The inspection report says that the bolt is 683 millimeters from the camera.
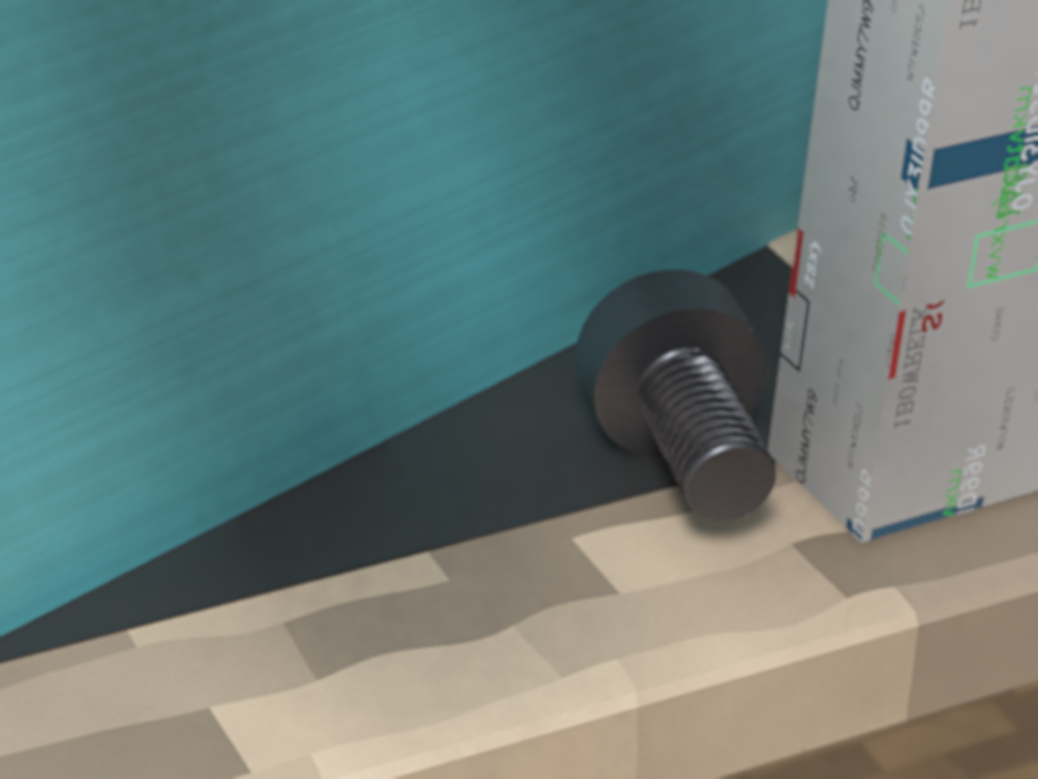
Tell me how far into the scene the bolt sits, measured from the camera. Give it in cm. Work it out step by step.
Depth ~ 68.3 cm (from the question)
Answer: 68.3 cm
